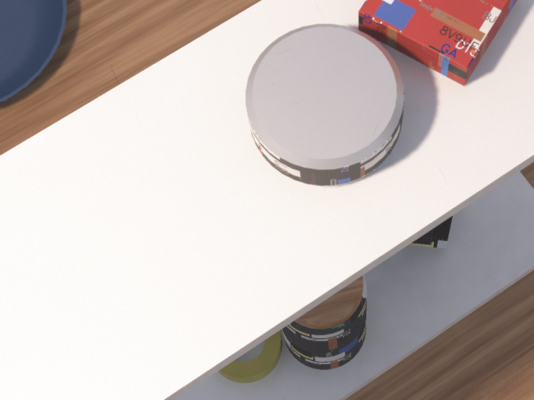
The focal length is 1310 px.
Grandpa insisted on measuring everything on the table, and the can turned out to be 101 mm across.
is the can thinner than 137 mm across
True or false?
true

